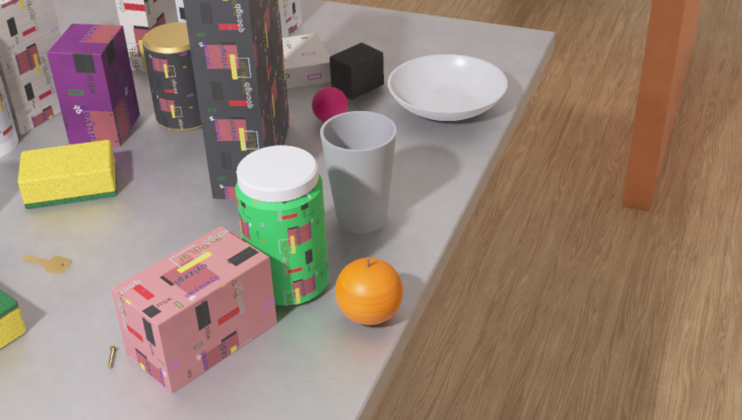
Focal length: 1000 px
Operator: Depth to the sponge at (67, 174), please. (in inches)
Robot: 42 inches
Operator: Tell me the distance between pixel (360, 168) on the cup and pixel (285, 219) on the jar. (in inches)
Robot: 5 inches
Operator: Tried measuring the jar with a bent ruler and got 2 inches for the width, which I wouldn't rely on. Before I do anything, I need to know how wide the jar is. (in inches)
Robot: 3 inches
